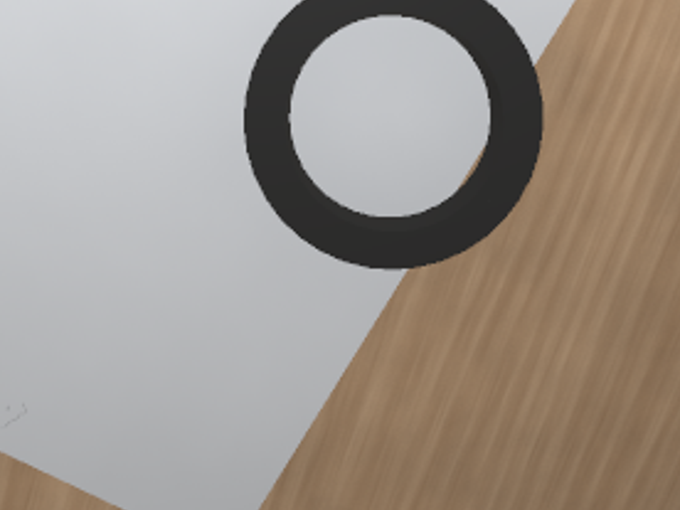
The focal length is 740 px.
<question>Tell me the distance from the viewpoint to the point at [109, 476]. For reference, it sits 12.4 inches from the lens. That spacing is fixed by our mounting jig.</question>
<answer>12.4 inches</answer>
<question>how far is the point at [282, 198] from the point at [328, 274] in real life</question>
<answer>approx. 1.8 inches</answer>
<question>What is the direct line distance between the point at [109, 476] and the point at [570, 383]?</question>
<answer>approx. 7.6 inches</answer>
